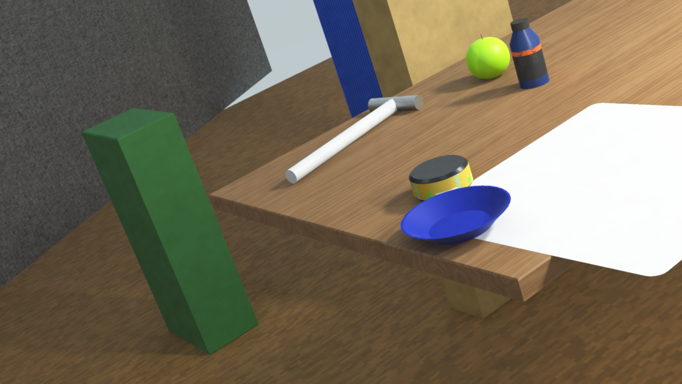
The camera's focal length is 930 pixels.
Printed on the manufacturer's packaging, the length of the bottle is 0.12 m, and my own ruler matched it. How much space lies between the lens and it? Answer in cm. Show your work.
Actual span ≈ 12.0 cm (given)
Opposite edges: (518, 19), (535, 87)
Span in pixels = √((535 - 518)² + (87 - 19)²) = 70 px
Depth = focal length × actual span / span in pixels = 930 × 12.0 / 70 = 159.4 cm
